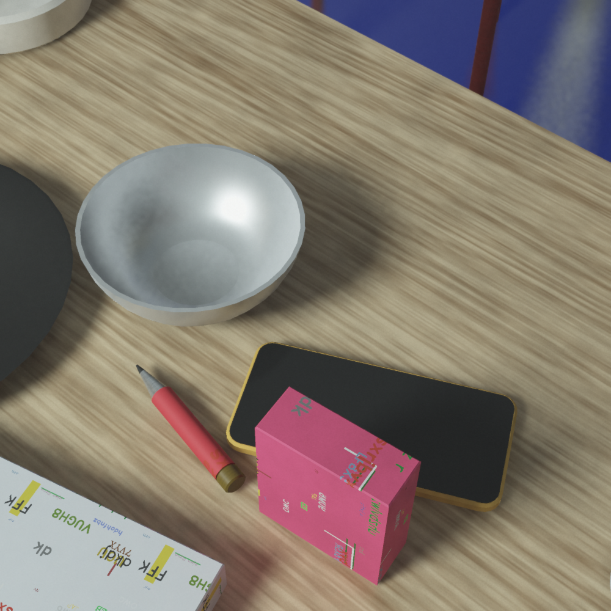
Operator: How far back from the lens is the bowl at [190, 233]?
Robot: 70.8 centimeters.
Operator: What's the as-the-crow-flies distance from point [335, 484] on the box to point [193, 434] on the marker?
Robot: 12.3 centimeters.
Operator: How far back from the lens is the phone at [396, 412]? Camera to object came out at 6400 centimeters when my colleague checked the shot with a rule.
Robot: Roughly 61.7 centimeters. The 6400 centimeters figure must have the wrong number or unit.
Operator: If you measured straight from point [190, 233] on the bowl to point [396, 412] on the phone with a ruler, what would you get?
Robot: 19.4 centimeters.
